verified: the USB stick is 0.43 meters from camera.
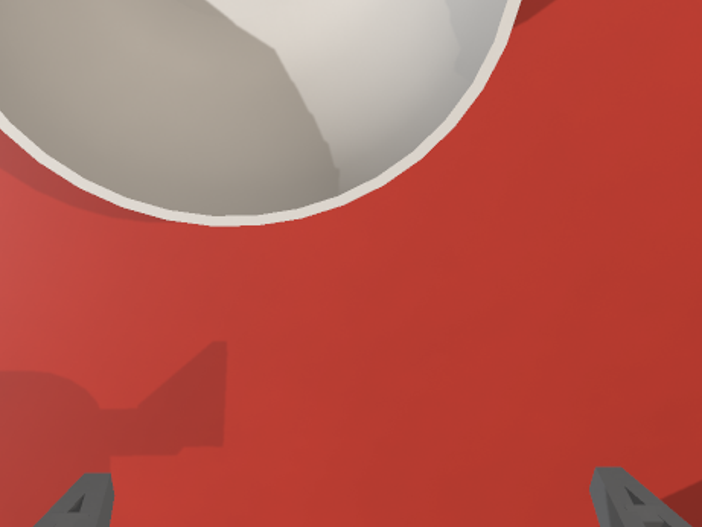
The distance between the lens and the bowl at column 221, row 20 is 0.222 meters.
